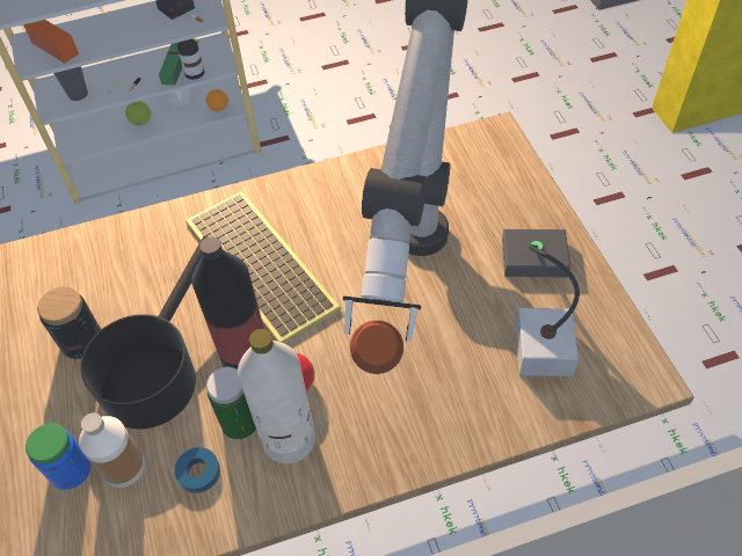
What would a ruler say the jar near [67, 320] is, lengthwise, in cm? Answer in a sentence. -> Along its longest axis, the jar near [67, 320] measures 11.3 centimeters.
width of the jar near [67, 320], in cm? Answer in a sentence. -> The span of the jar near [67, 320] from edge to edge is 7.5 centimeters.
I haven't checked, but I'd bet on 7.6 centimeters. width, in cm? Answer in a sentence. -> Edge to edge, the jar near [67, 320] spans 7.5 centimeters.
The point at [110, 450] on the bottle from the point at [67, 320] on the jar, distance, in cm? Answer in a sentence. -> A string stretched from the point at [110, 450] on the bottle to the point at [67, 320] on the jar would measure 26.4 centimeters.
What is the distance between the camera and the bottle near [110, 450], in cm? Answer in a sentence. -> The camera depth at the bottle near [110, 450] is 117.9 centimeters.
